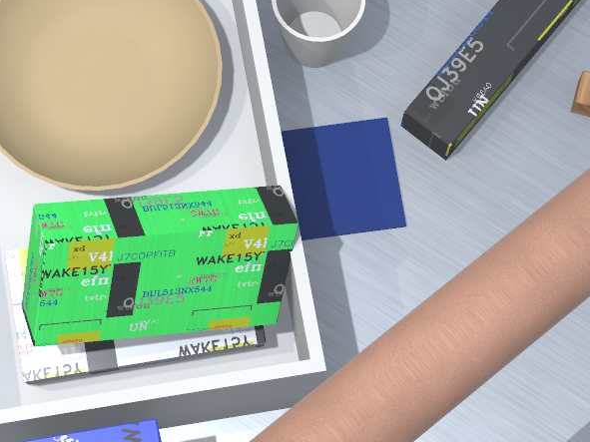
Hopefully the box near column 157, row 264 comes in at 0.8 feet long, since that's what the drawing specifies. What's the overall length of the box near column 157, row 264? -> 0.6 feet
